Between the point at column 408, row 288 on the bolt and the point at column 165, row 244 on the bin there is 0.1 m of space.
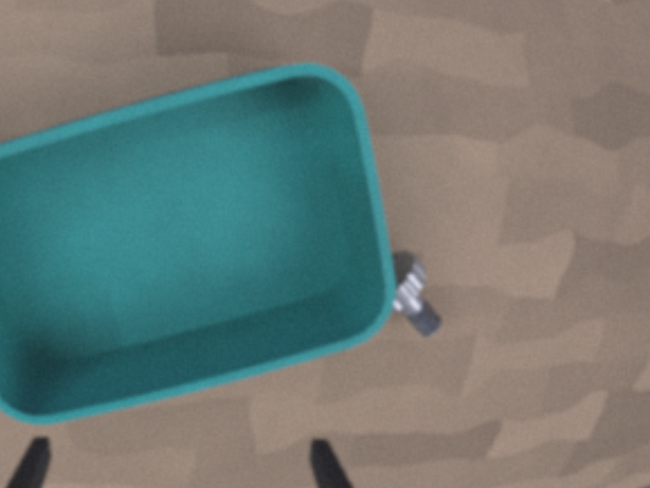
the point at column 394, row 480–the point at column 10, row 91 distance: 0.269 m.
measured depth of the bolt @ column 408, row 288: 0.234 m.
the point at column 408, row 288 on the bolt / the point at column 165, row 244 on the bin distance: 0.1 m.
